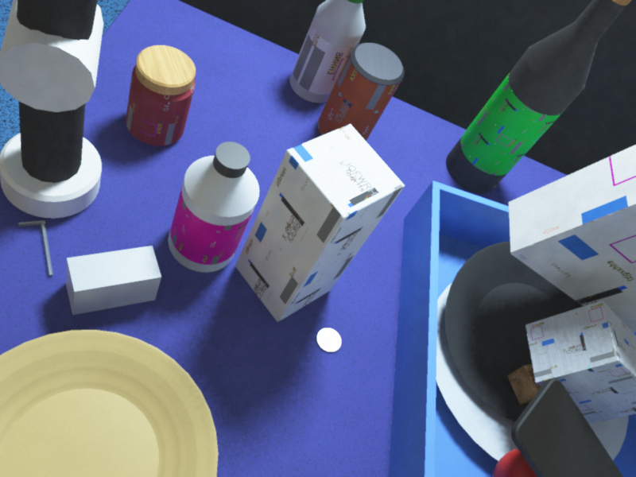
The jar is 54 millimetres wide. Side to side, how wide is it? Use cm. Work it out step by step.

Physical size = 5.4 cm (as stated)
There's nothing to calculate: the width is 5.4 cm.
